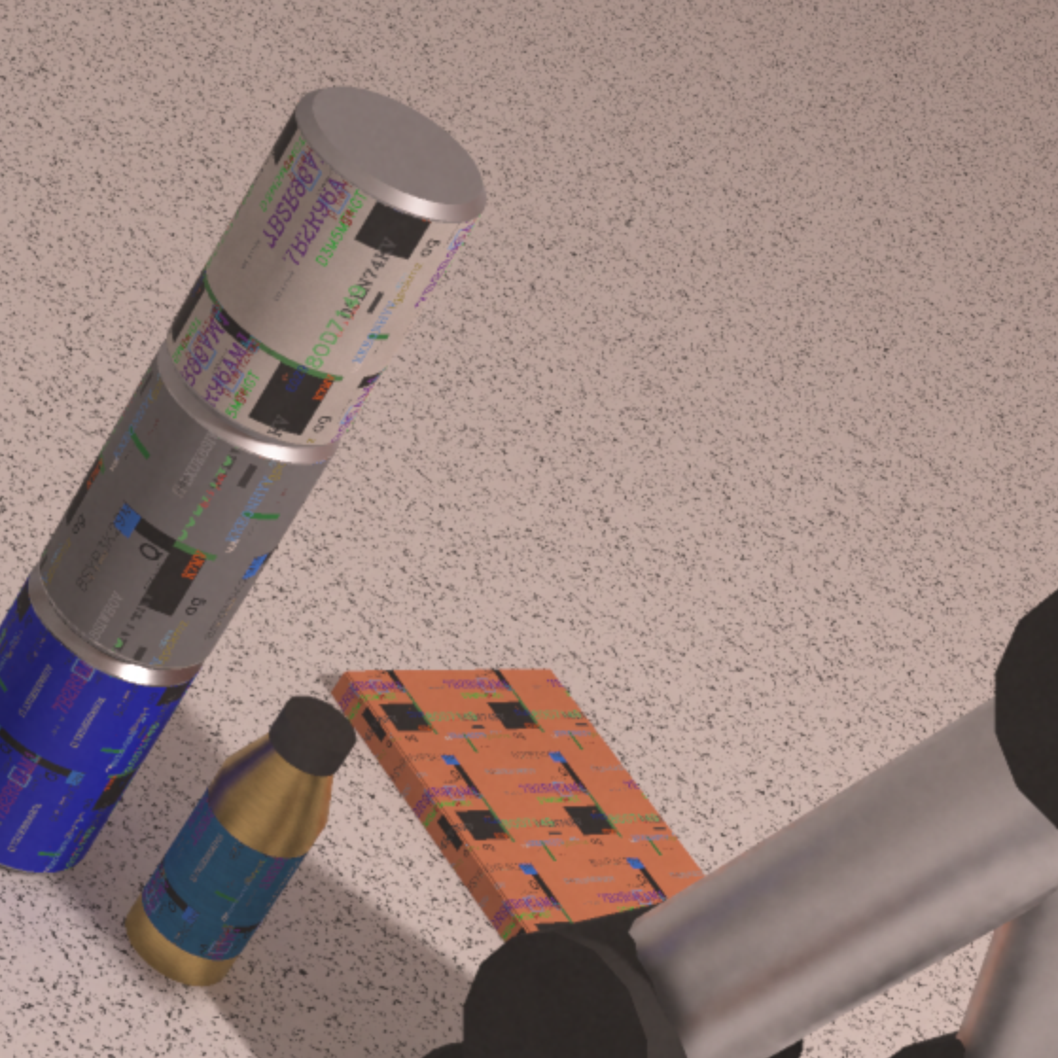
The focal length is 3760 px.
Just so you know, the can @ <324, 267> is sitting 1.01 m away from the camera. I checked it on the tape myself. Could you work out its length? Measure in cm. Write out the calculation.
Depth ≈ 101.0 cm (given)
Opposite edges: (235, 426), (415, 112)
Apparent size = √((415 − 235)² + (426 − 112)²) = 362 px
Actual size = depth × apparent size ÷ focal length = 101.0 × 362 ÷ 3760 = 9.7 cm
